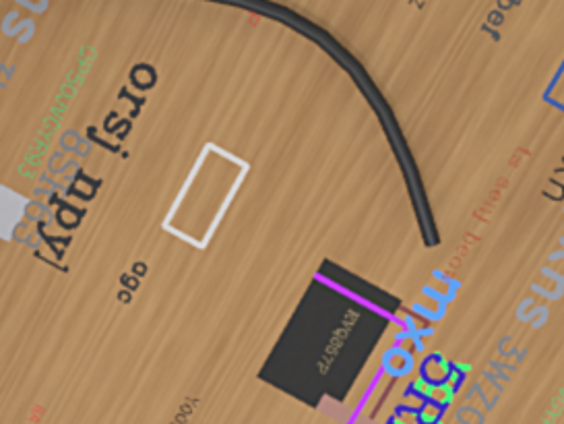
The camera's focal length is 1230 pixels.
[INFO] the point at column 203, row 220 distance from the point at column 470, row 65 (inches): 4.3
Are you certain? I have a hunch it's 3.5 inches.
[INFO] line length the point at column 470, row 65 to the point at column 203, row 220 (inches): 4.3
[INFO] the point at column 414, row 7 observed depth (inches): 16.4
